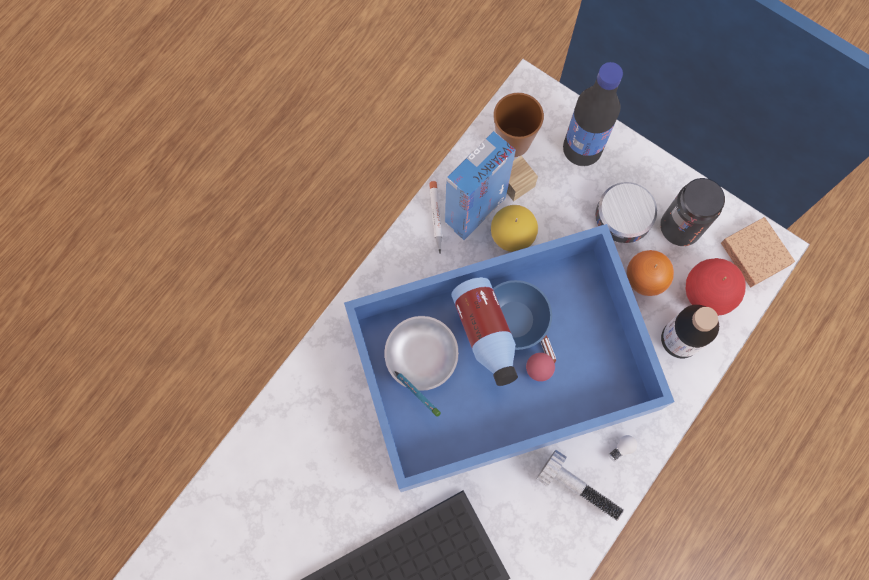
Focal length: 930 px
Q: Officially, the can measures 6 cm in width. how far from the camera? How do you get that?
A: Actual size ≈ 6.0 cm (from the question)
Endpoints: (605, 191), (647, 232)
Apparent size = √((647 − 605)² + (232 − 191)²) = 59 px
Distance = focal length × actual size / apparent size = 930 × 6.0 / 59 = 94.6 cm
